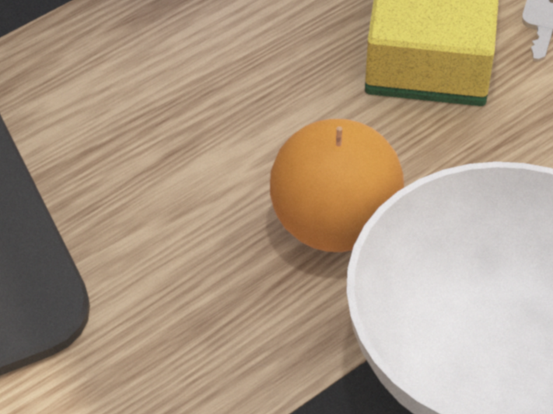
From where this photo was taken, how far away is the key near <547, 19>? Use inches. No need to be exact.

31 inches

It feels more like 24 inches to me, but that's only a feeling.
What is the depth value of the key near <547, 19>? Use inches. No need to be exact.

31 inches

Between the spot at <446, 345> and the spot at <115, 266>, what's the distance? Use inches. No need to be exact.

6 inches

